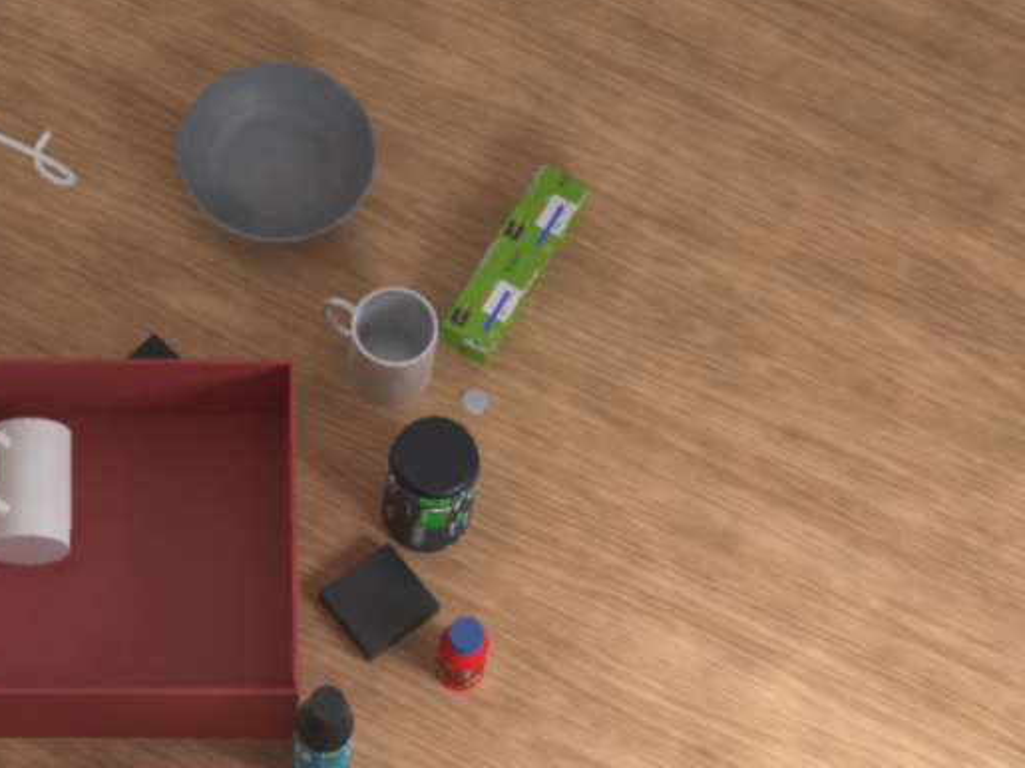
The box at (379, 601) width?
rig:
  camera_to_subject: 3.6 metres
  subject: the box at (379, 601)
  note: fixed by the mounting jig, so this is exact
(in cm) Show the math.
Depth = 360.0 cm (given)
Opposite edges: (342, 628), (415, 576)
Apparent size = √((415 - 342)² + (628 - 576)²) = 90 px
Focal length ≈ 4170 px
Physical size = depth × apparent size / focal length = 360.0 × 90 / 4170 = 7.8 cm
